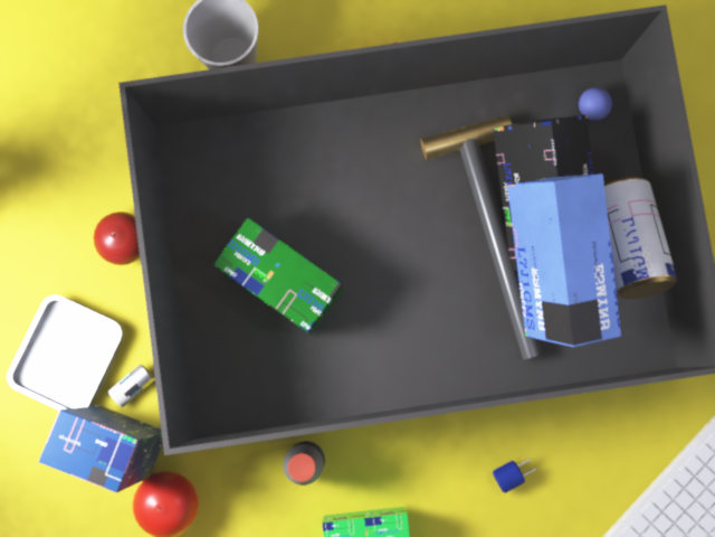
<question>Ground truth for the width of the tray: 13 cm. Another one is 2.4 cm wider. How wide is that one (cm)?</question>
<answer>15.4 cm</answer>
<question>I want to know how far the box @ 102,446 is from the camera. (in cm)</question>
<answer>about 123.8 cm</answer>
